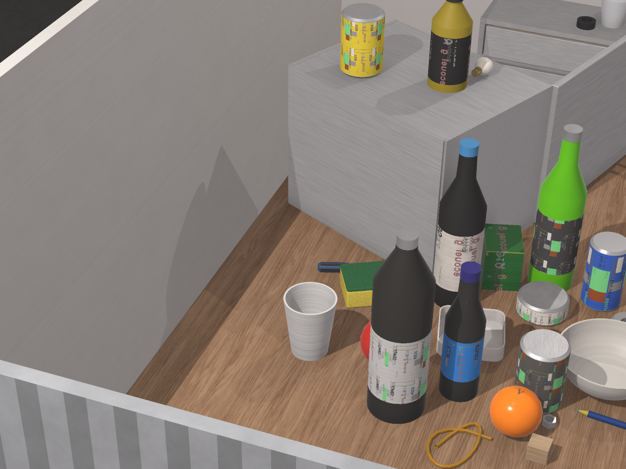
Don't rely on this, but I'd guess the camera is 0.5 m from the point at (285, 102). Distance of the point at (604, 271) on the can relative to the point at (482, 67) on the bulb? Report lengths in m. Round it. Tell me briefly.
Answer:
Somewhere around 0.4 m.
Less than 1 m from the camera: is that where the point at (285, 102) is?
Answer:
no
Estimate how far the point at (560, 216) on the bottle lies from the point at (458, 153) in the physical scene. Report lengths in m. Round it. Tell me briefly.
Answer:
0.2 m
